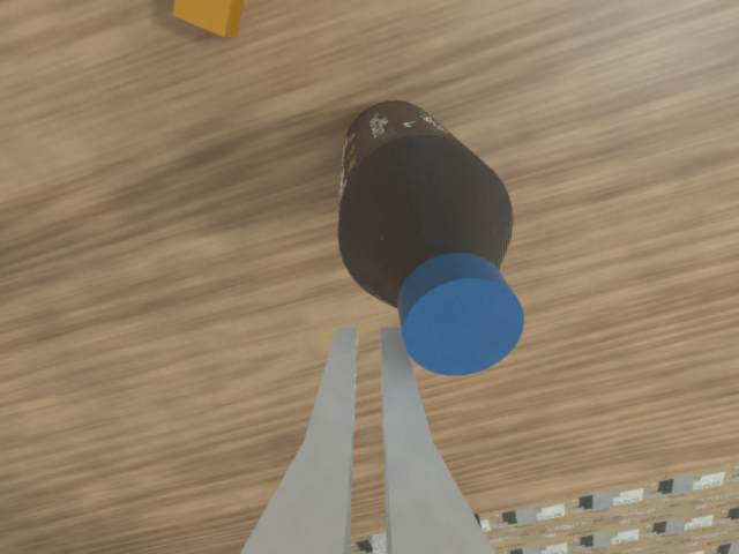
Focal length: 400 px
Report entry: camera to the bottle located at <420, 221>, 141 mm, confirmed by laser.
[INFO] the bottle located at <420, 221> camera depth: 141 mm.
